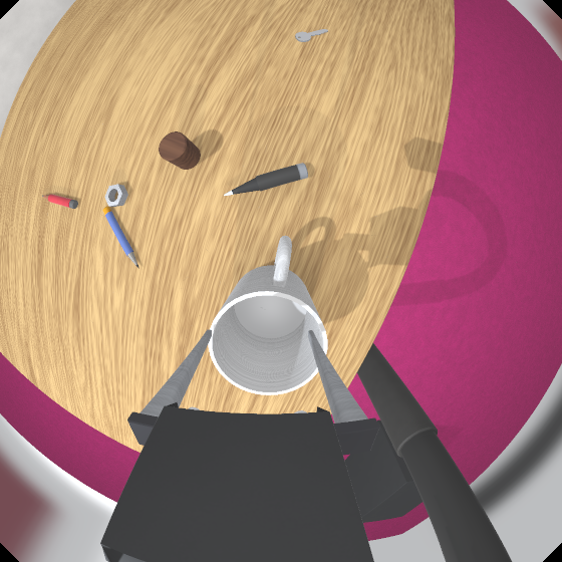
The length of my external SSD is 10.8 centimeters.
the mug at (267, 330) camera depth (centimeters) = 27.7
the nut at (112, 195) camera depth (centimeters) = 23.4
